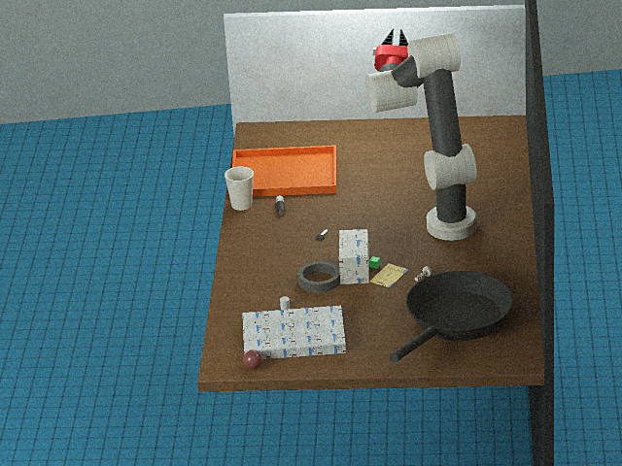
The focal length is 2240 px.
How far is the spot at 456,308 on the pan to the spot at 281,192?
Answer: 2.2 ft.
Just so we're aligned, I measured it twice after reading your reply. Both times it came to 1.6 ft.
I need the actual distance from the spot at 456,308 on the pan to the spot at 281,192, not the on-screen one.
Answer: 1.6 ft.
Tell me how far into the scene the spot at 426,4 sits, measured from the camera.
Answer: 17.9 ft.
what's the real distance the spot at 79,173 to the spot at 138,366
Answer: 2.7 ft.
